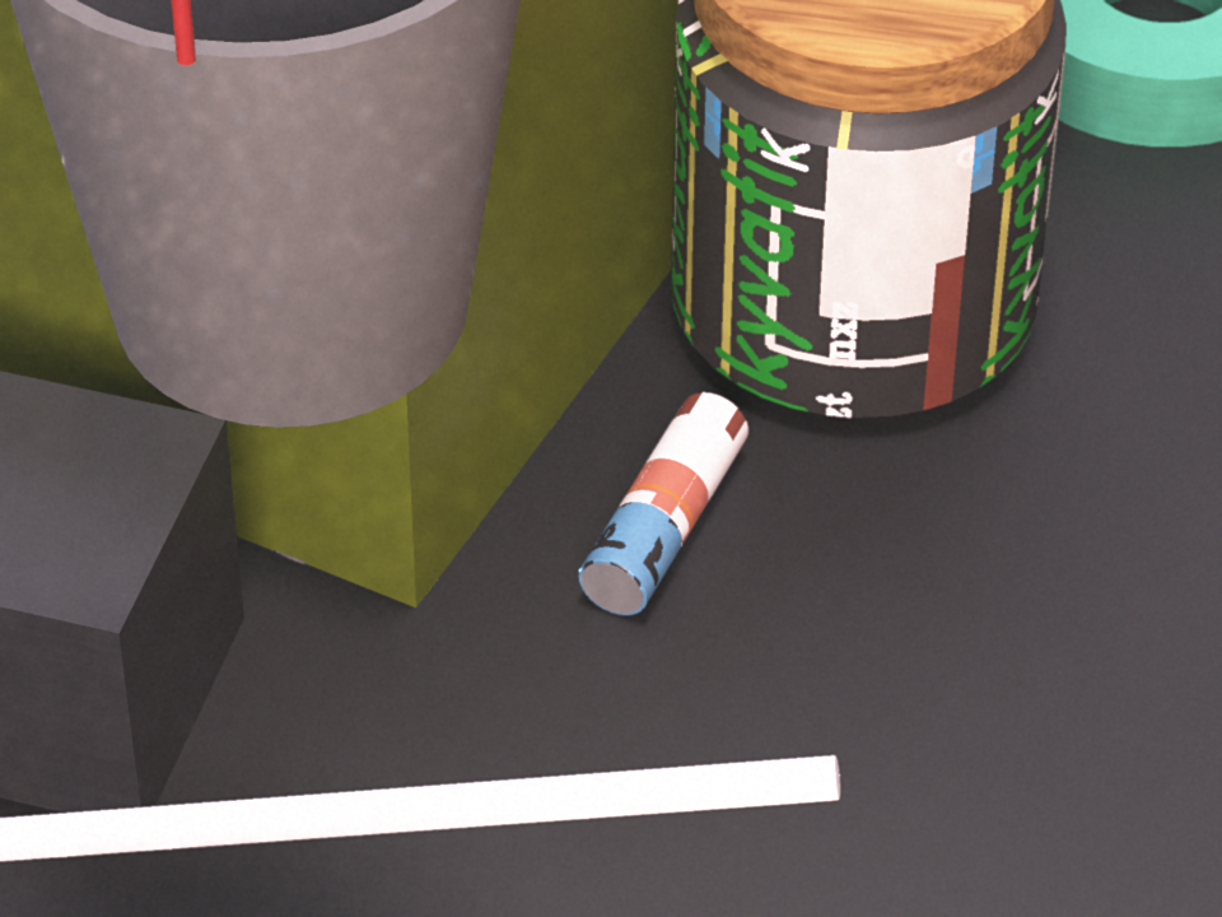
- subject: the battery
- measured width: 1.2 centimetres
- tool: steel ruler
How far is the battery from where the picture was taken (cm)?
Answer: 68.3
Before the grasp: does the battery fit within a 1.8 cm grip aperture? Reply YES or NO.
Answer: YES
